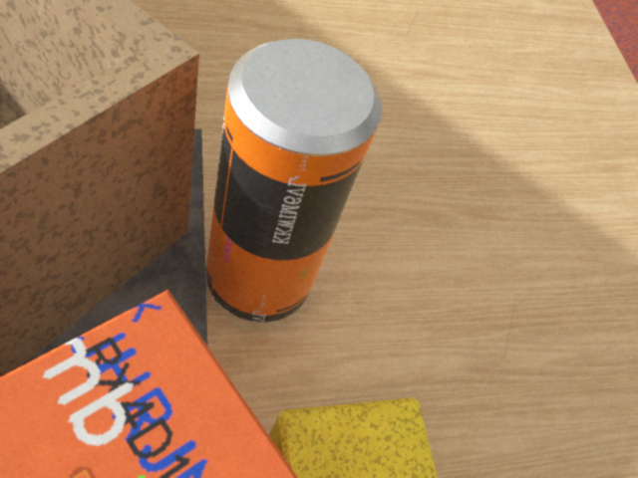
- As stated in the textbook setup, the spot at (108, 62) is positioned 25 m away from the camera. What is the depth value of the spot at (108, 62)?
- About 25 centimeters, going by the photo. Is 25 m a typo?
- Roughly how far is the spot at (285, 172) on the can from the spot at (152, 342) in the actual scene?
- 11 centimeters.
